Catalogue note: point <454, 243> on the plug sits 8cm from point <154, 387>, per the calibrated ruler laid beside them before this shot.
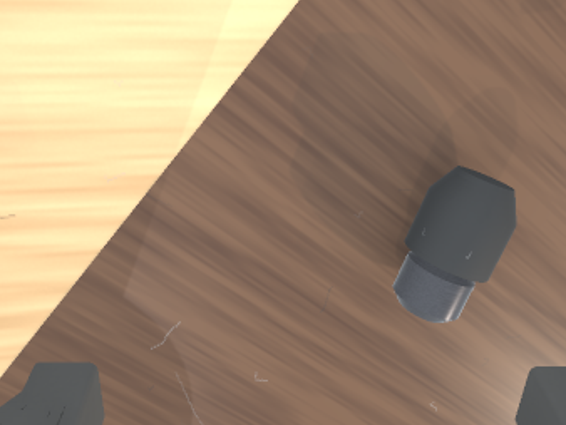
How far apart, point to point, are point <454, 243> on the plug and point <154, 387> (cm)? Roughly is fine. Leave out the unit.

8

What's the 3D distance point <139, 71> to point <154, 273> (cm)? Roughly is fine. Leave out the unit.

5

